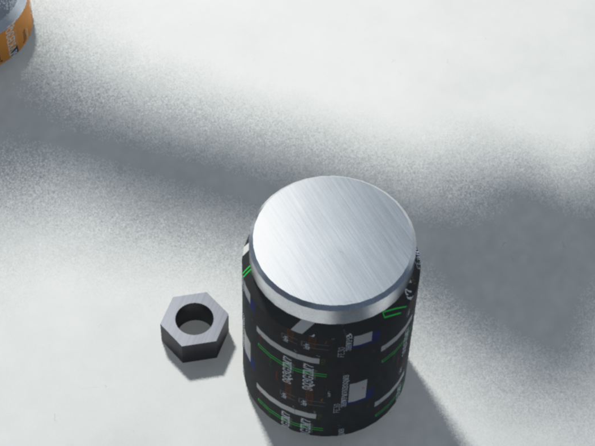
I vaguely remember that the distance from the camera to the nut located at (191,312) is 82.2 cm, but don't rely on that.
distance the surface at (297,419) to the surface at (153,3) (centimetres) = 32.6
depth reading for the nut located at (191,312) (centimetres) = 87.9
